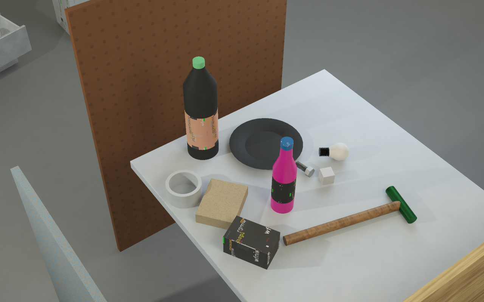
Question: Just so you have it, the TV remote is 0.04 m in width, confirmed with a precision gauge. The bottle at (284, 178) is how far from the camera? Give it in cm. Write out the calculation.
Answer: Physical span ≈ 5.9 cm
Endpoints: (272, 174), (296, 176)
Span in the image = √((296 − 272)² + (176 − 174)²) = 24 px
Focal length ≈ 630 px
Distance from the camera = focal length × physical span ÷ span in the image = 630 × 5.9 ÷ 24 = 154.9 cm
